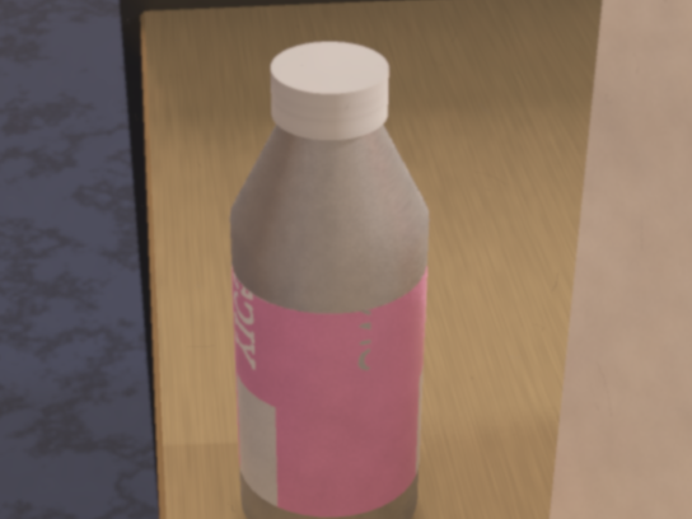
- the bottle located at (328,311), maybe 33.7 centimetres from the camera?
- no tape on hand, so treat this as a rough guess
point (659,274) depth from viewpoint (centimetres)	34
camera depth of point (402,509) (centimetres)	47
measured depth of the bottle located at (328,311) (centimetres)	41.9
